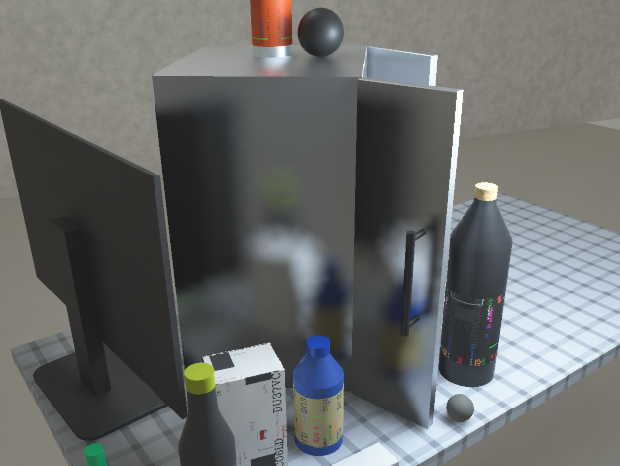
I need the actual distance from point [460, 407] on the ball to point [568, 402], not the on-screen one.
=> ~138.5cm
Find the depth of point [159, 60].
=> ~392.7cm
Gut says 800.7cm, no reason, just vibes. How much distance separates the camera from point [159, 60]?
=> ~392.7cm
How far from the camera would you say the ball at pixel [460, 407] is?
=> ~89.7cm
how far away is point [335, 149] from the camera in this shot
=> ~83.2cm
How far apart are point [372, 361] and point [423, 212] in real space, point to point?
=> ~25.4cm
